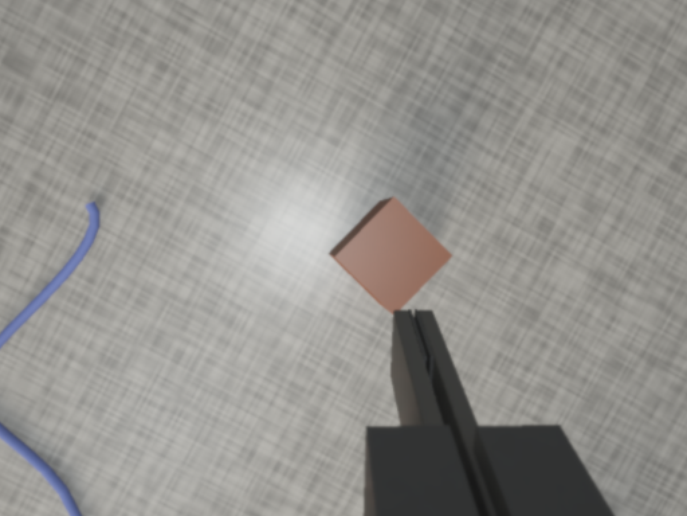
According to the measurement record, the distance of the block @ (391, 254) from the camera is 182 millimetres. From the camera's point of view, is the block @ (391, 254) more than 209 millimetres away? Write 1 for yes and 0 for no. 0
